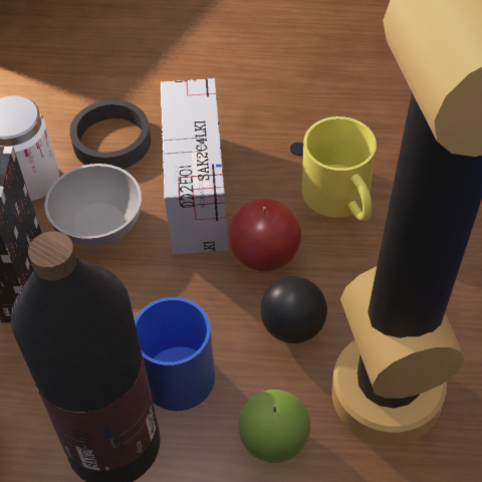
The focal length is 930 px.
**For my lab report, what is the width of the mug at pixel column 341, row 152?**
7 cm

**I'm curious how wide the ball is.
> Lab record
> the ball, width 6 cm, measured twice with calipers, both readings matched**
6 cm

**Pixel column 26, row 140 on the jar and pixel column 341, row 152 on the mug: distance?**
32 cm

